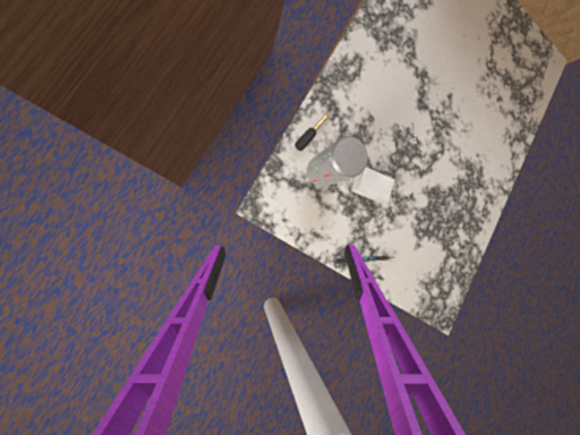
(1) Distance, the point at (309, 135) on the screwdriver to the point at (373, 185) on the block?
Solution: 6.6 inches.
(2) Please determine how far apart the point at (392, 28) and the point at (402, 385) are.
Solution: 27 inches.
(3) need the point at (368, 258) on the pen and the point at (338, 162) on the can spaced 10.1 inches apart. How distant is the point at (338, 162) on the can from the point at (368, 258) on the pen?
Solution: 9.7 inches.
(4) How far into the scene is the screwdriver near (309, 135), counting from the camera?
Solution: 17.1 inches.
